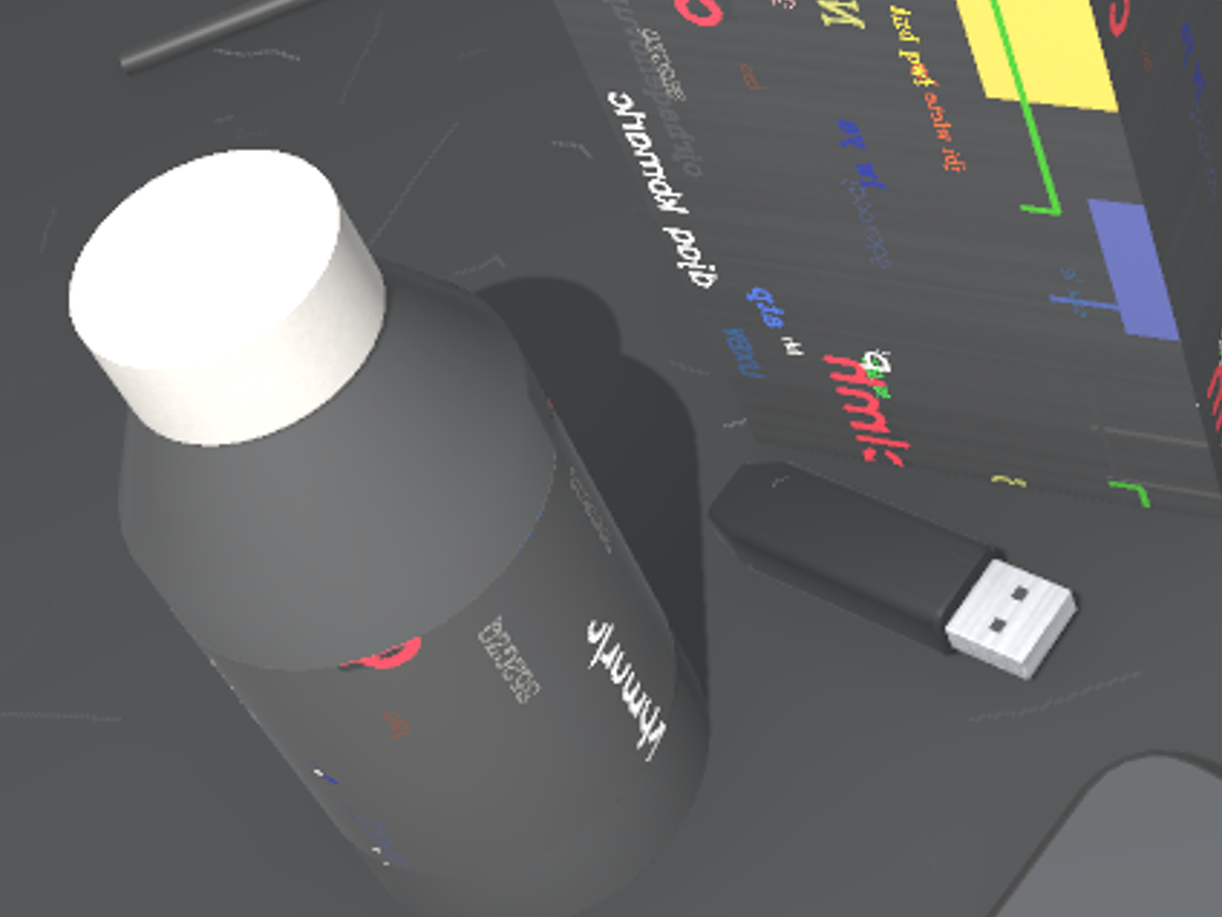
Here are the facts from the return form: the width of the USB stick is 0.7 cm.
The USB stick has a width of 0.7 cm.
